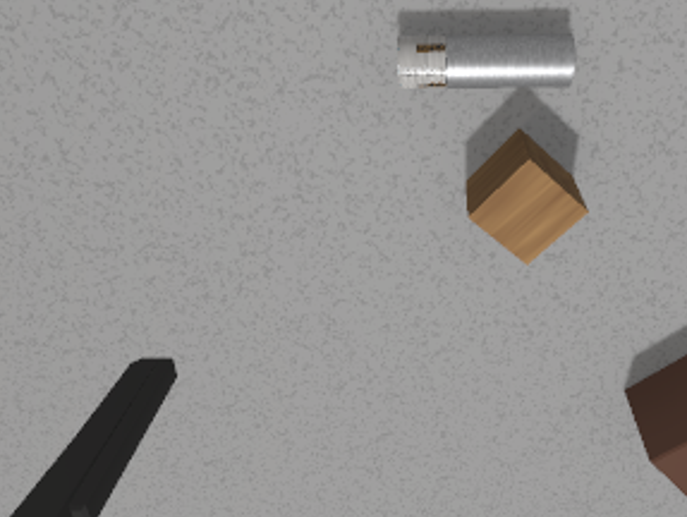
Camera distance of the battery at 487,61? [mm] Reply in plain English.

The distance from the camera to the battery at 487,61 is 226 millimetres.

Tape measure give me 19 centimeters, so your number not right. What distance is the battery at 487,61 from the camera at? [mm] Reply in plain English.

The battery at 487,61 is at a depth of 190 millimetres.

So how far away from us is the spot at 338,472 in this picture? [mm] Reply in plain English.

The distance between the lens and the spot at 338,472 is 336 millimetres.

